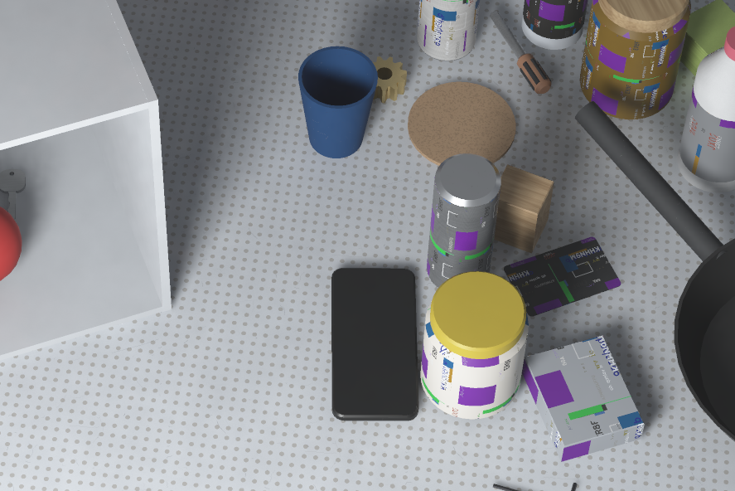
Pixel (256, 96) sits 7 feet from the camera.
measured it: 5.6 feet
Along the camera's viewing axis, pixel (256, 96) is 5.6 feet out.
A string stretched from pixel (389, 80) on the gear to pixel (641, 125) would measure 0.6 feet.
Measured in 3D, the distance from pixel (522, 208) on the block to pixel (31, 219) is 1.1 feet.
